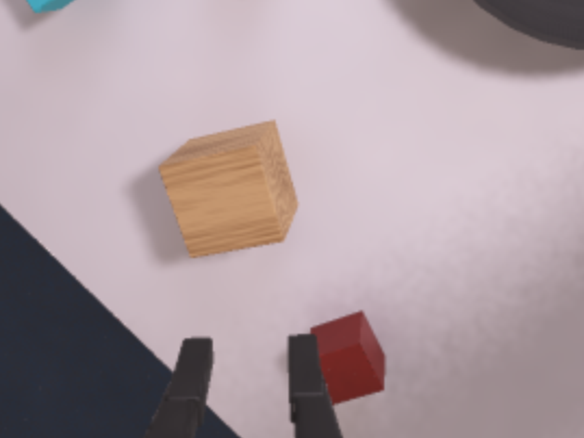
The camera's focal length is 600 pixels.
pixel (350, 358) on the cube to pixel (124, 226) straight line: 0.157 m.
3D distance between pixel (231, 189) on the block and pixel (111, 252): 0.124 m.
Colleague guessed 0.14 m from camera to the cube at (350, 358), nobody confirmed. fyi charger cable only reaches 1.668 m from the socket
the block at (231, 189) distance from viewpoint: 0.292 m.
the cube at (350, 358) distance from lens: 0.339 m.
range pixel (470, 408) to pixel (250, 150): 0.225 m.
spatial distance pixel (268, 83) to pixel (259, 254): 0.102 m.
